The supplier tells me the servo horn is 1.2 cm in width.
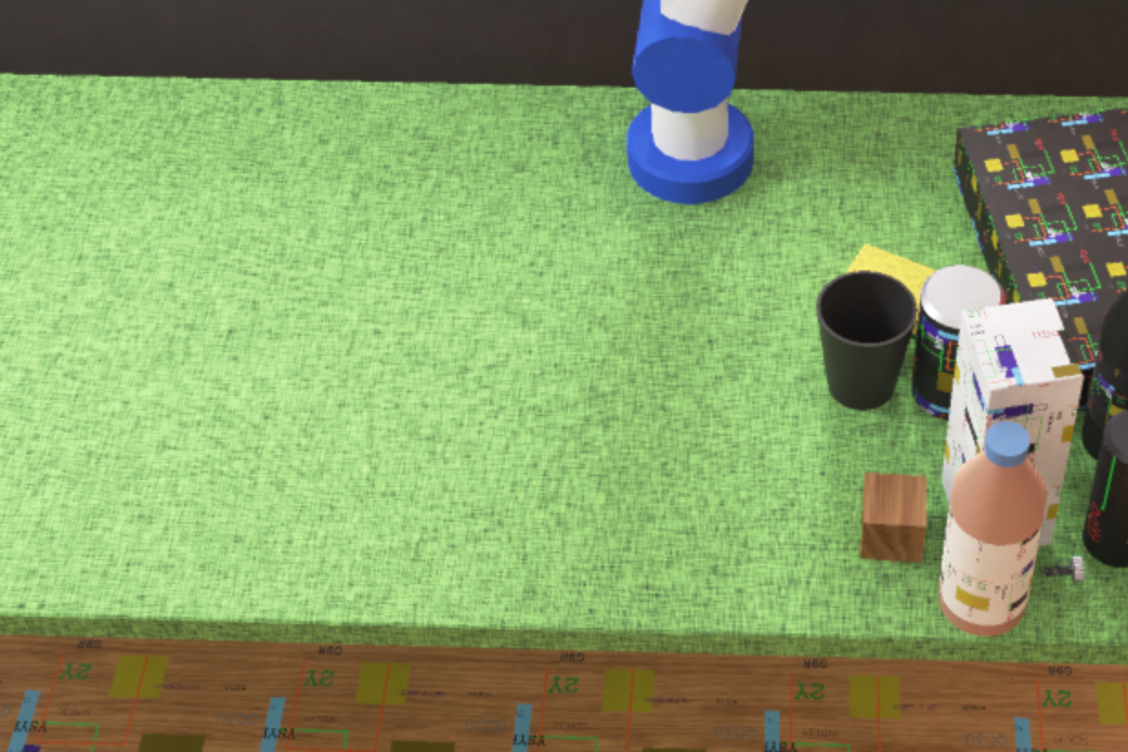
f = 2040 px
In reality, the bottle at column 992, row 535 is 6 cm wide.
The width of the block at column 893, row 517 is 5 cm.
